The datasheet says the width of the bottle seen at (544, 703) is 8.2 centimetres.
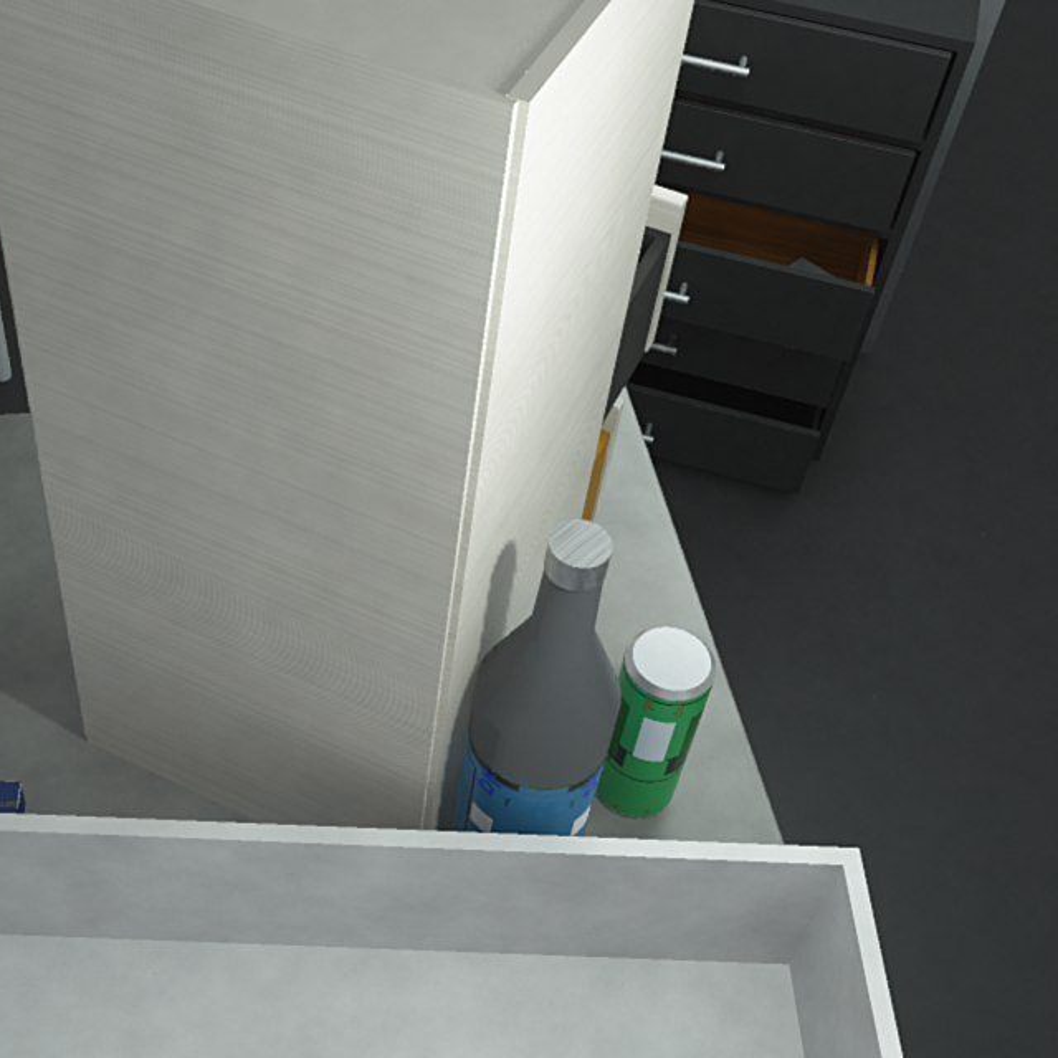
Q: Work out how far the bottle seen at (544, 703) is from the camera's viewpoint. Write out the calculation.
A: Physical size = 8.2 cm (given)
Endpoints: (478, 668), (619, 692)
Size in the image = sqrt((619 - 478)^2 + (692 - 668)^2) = 143 px
Focal length ≈ 1530 px
Distance = focal length * physical size / size in the image = 1530 * 8.2 / 143 = 87.7 cm
